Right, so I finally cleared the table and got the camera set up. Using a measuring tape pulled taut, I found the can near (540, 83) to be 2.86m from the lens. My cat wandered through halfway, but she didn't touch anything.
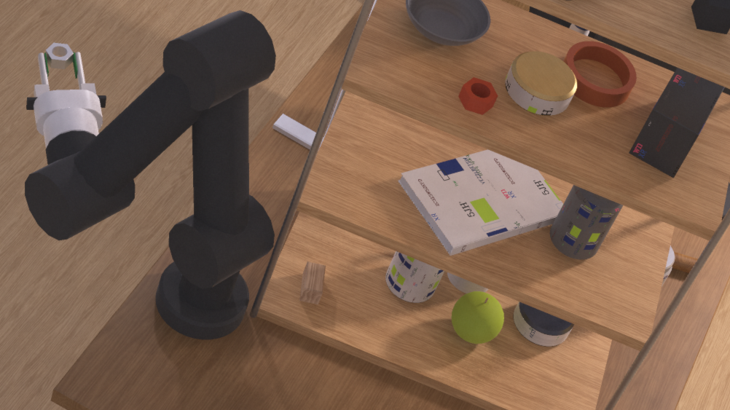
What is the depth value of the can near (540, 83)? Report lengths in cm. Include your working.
Distance ≈ 286.0 cm (given)
There's nothing to calculate: the depth is 286.0 cm.
